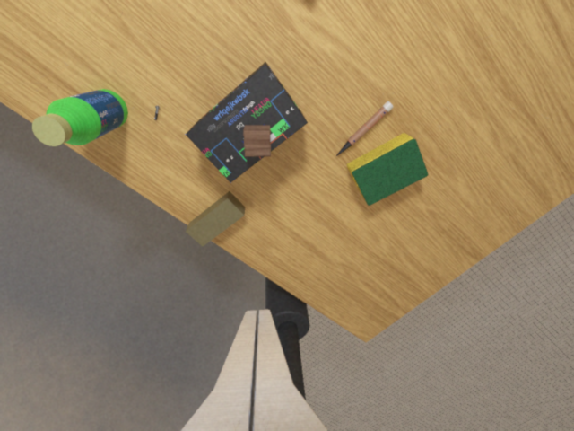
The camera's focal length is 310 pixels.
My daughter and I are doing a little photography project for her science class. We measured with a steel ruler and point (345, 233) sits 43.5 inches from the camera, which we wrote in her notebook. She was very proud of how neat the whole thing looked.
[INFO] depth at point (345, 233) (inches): 43.5
